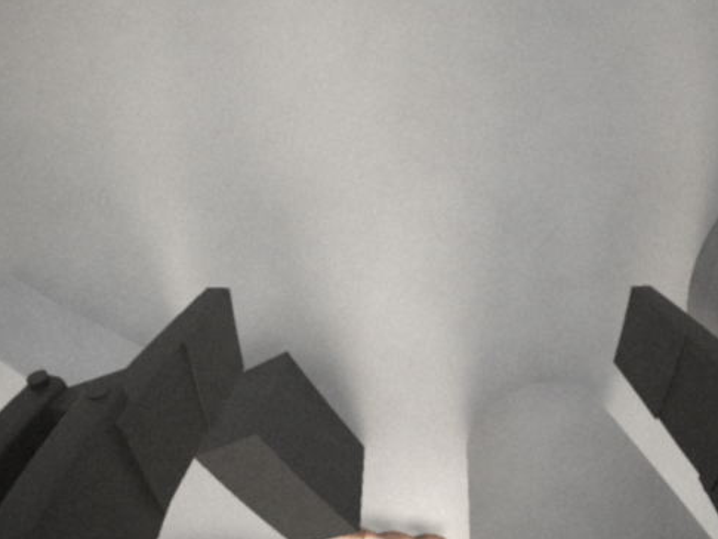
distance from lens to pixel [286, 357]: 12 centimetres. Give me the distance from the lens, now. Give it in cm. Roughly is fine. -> The depth is 12 centimetres.
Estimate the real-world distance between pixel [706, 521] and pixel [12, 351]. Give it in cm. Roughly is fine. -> Straight line: 34 centimetres.
